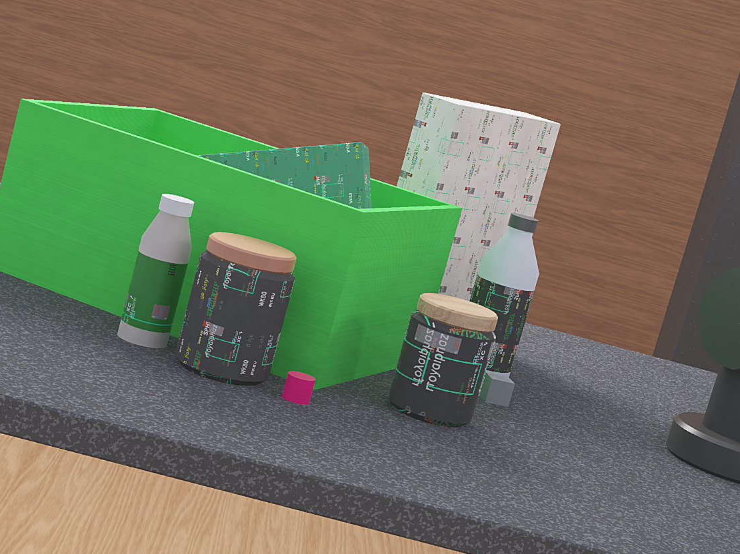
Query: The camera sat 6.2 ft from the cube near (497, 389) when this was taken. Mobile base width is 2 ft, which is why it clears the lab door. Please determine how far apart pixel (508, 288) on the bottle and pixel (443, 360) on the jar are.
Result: It comes to 0.9 ft.
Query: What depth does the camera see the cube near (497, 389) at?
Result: The depth is 6.2 ft.
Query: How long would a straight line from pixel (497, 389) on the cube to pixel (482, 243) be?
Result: I get 0.9 ft.
